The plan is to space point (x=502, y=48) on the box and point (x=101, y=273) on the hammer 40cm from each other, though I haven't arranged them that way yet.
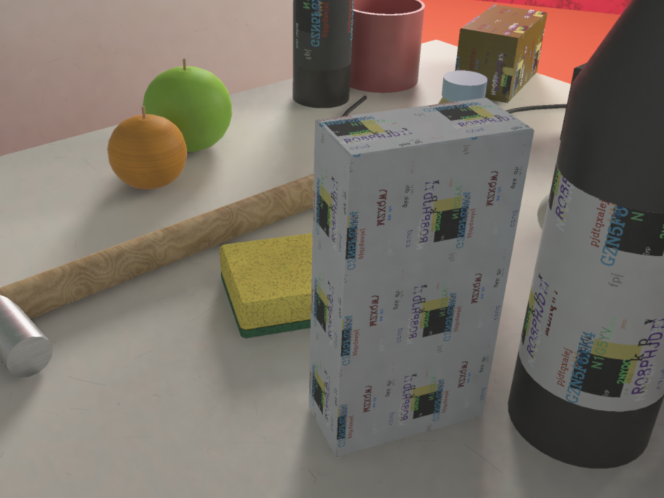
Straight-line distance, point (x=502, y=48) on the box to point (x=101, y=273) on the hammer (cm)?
49.6

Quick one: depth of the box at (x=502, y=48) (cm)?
81.1

